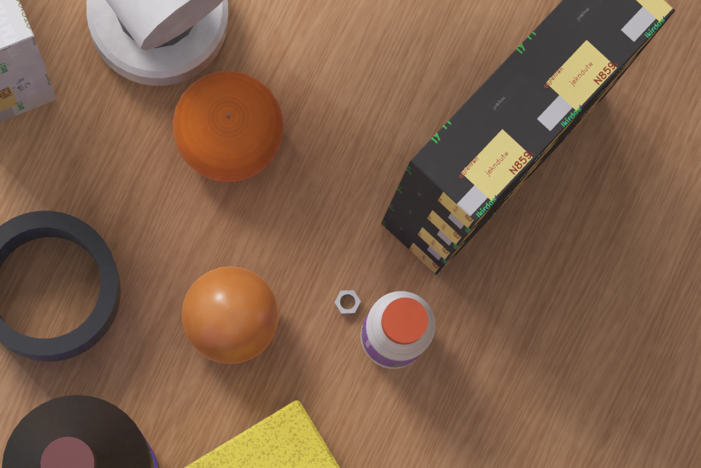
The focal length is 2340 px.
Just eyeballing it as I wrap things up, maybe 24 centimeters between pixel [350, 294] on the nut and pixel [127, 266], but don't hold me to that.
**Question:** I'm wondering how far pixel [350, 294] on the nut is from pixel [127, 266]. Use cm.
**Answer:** Roughly 16 centimeters

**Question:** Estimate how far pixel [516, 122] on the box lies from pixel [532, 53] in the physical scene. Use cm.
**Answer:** Roughly 4 centimeters

